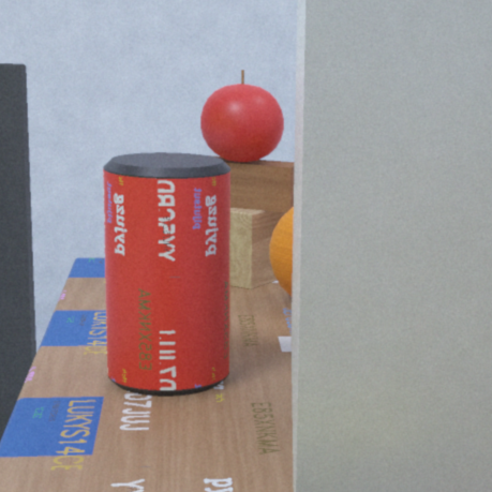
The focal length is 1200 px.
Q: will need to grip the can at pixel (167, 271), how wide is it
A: approx. 0.064 m
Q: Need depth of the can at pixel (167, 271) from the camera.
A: approx. 0.614 m
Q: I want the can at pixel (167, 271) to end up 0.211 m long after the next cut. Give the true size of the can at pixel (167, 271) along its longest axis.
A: approx. 0.129 m
